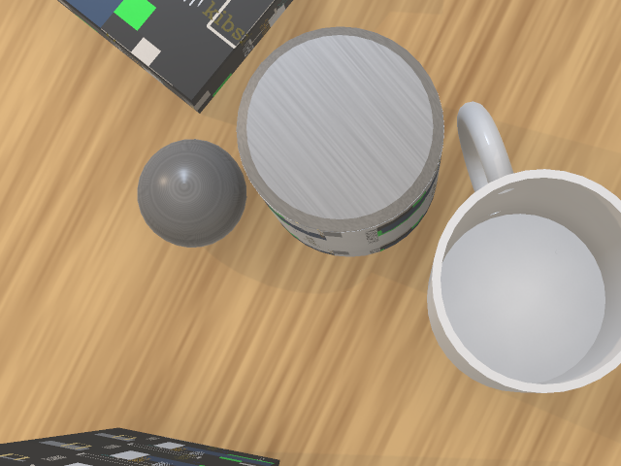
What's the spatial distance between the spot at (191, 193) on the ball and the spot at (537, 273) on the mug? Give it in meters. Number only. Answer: 0.148
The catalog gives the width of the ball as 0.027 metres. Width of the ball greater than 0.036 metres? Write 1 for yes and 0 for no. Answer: 0
